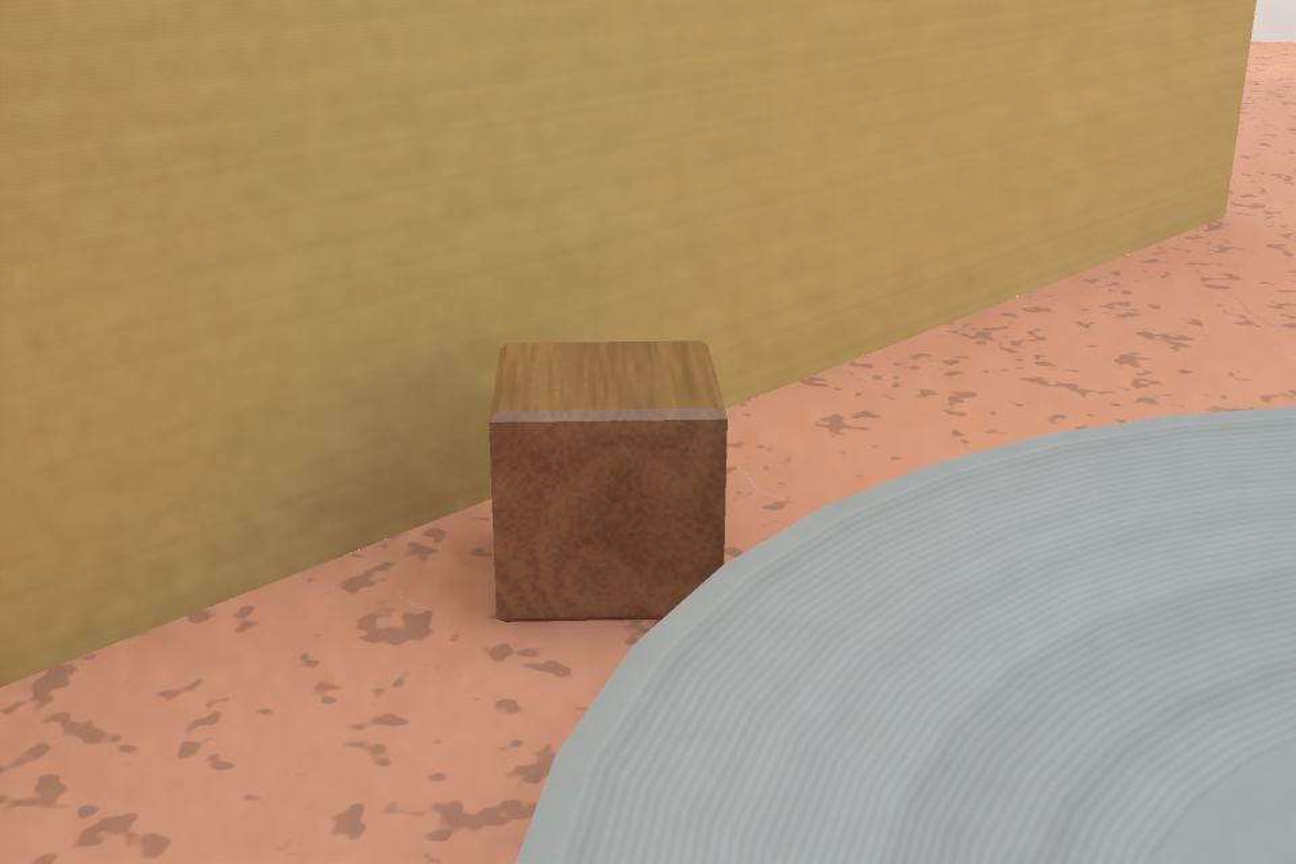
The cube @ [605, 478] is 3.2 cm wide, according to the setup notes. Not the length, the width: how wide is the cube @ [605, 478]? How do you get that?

True size ≈ 3.2 cm (your figure)
There's nothing to calculate: the width is 3.2 cm.
